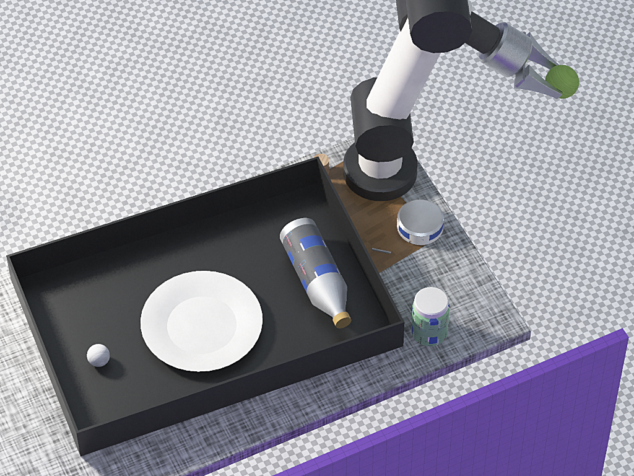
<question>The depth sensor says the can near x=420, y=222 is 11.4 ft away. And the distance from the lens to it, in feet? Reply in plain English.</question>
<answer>The answer is 11.4 ft.</answer>
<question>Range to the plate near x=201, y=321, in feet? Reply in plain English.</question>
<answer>It's 11.1 ft away.</answer>
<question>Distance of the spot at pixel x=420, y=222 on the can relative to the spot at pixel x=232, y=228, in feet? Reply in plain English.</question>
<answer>Straight line: 1 ft.</answer>
